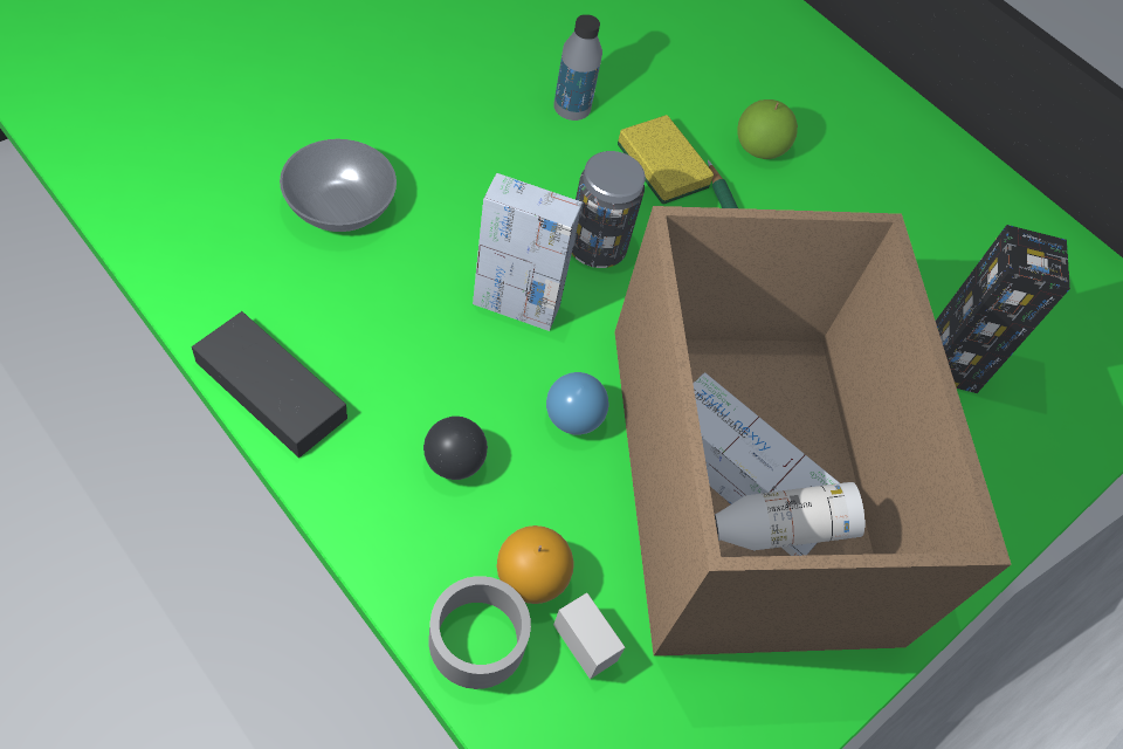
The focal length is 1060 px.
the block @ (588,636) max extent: 2.7 inches
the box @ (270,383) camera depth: 43.3 inches
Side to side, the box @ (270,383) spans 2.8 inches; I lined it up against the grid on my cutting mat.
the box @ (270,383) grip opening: 2.8 inches
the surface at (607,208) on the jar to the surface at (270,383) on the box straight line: 16 inches
